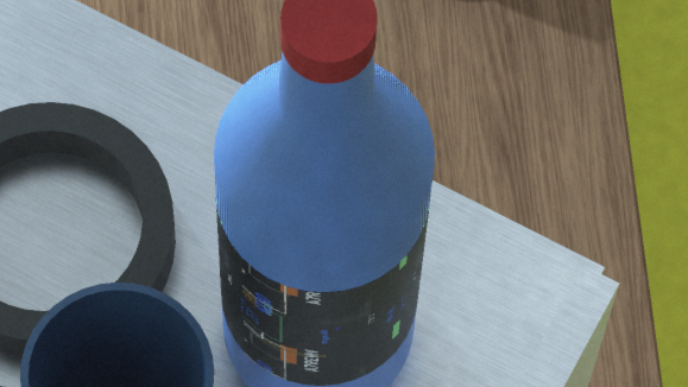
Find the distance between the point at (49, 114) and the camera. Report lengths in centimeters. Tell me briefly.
Roughly 126.9 centimetres from the viewpoint.
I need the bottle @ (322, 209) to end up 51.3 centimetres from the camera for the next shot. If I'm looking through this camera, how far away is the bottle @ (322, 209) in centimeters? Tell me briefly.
About 106.1 centimetres from the camera.
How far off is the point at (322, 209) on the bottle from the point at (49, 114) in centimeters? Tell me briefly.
~23.9 centimetres
